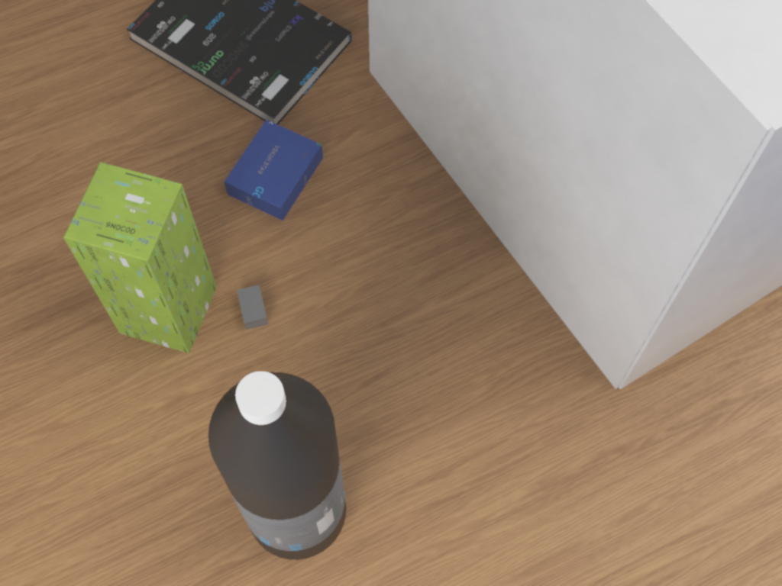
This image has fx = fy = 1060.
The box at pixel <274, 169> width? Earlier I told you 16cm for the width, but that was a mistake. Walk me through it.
Distance from the camera: about 107.0 cm
Edge pixels: (245, 151), (303, 187)
Apparent size = sqrt((303 - 245)^2 + (187 - 151)^2) = 68 px
True size = distance from the camera * apparent size / focal length = 107.0 * 68 / 1060 = 6.9 cm
